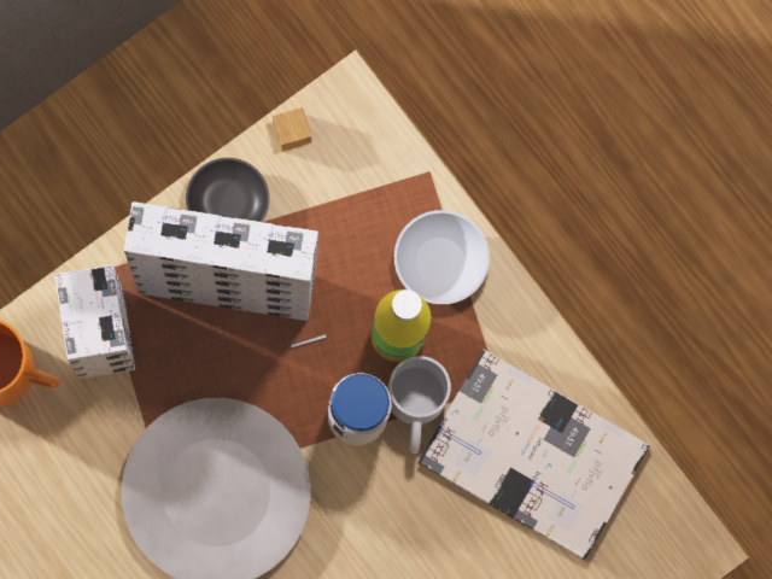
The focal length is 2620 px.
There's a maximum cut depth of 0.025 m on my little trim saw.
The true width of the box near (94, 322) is 0.07 m.
